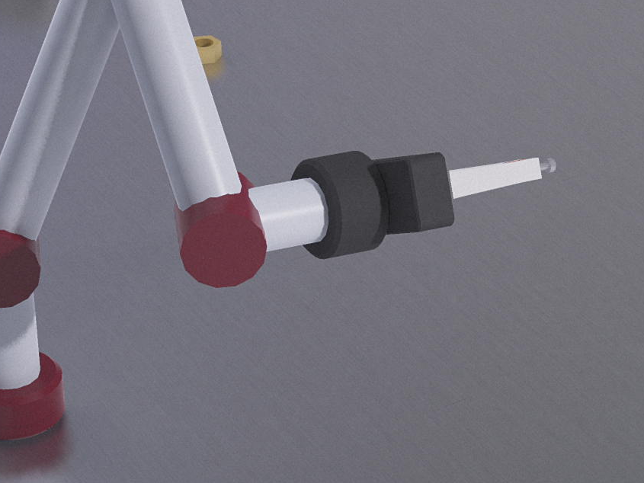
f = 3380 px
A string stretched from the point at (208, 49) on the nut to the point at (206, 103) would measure 0.6 metres.
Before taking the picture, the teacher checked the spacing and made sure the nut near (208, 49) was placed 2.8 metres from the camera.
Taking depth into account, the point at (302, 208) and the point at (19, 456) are 0.3 metres apart.
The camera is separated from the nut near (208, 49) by 2.8 metres.
